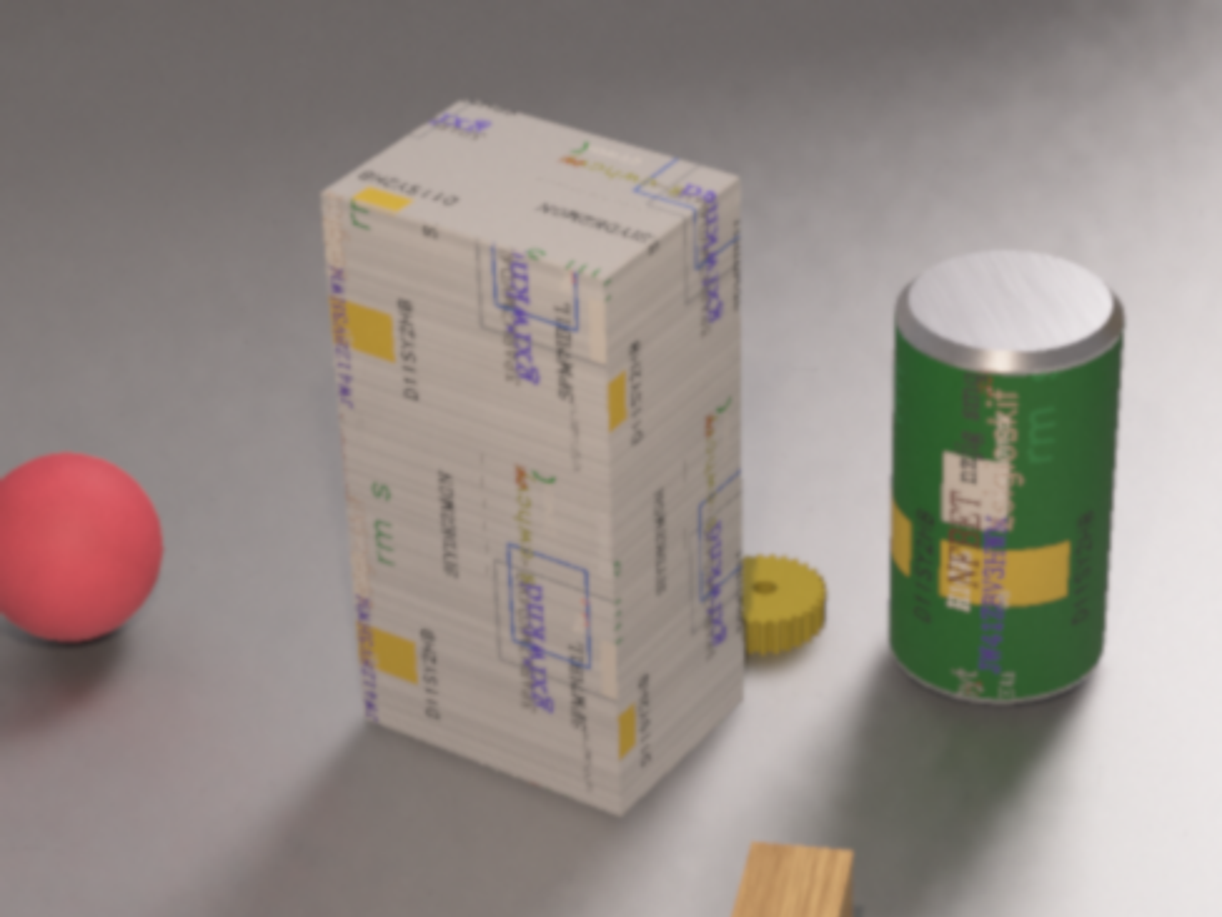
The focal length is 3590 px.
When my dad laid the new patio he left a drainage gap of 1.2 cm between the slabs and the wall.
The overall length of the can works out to 13.3 cm.
